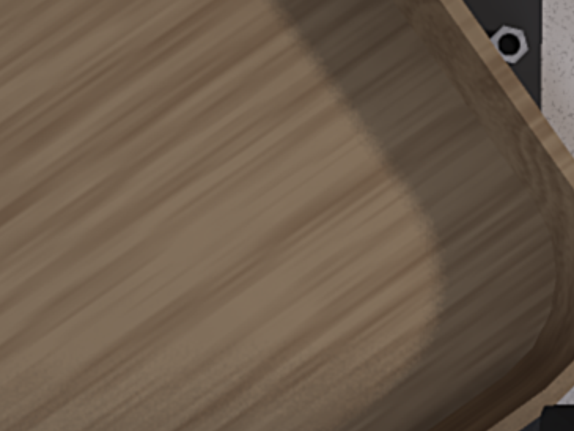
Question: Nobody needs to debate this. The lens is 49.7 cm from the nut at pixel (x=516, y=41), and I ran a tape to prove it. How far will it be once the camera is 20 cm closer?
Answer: 29.7 cm.

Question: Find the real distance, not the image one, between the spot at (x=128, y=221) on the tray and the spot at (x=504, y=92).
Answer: About 18.8 cm.

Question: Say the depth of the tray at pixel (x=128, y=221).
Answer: About 46.3 cm.

